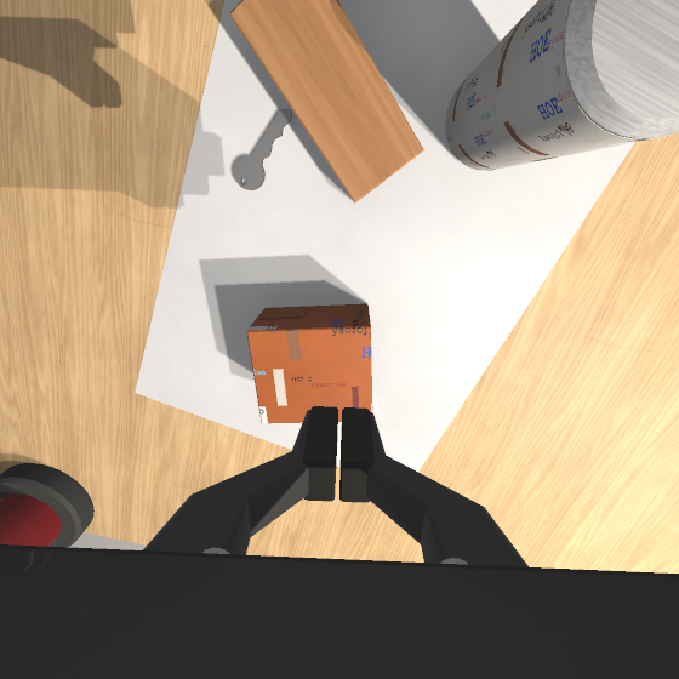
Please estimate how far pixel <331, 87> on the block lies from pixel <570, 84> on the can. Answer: Approximately 0.126 m.
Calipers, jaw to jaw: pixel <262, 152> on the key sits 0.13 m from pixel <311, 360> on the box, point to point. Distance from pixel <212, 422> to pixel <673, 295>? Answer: 0.351 m
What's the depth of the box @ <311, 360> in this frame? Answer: That's 0.215 m.
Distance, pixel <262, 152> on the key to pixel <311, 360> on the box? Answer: It comes to 0.13 m.
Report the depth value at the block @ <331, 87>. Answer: 0.181 m from the camera.
